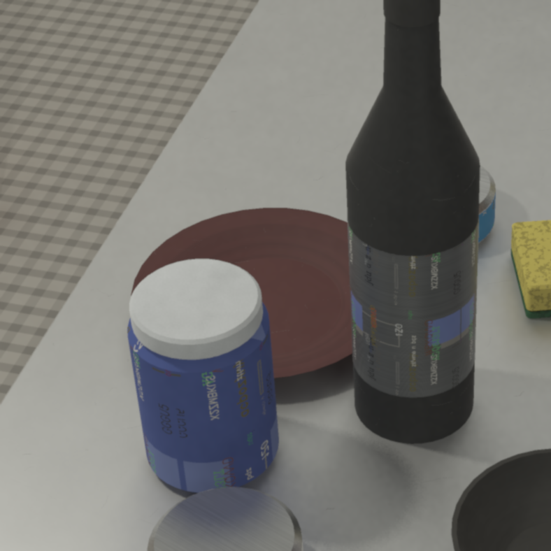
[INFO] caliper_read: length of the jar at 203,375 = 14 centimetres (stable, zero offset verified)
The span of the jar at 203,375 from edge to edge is 8 centimetres.
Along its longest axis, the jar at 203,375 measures 14 centimetres.
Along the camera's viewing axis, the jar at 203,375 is 92 centimetres out.
